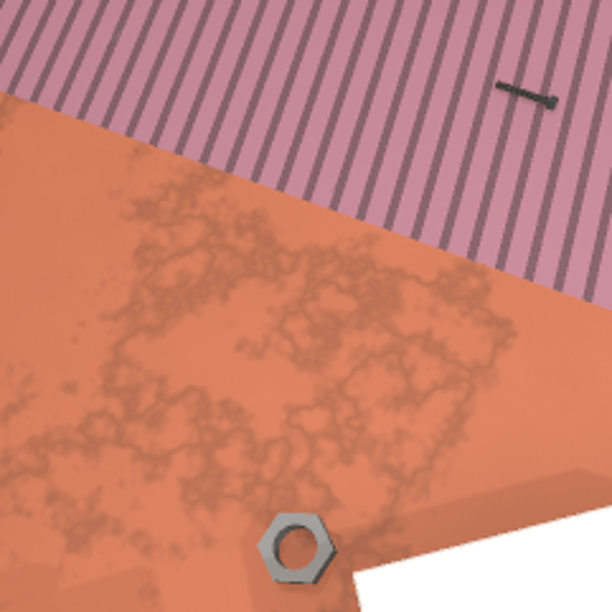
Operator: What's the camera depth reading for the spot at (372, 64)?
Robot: 321 millimetres.
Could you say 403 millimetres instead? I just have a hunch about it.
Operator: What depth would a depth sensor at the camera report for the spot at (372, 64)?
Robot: 321 millimetres.
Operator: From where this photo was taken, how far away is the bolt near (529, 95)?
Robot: 303 millimetres.
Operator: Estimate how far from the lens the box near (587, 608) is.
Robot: 197 millimetres.
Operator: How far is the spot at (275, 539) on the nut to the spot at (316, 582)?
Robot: 17 millimetres.
